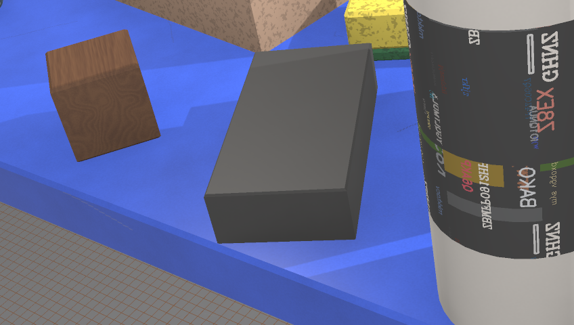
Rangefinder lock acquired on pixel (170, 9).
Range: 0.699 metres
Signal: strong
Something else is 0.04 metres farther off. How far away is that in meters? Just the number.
0.739
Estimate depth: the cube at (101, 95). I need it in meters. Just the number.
0.551
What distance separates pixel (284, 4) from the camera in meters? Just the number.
0.639
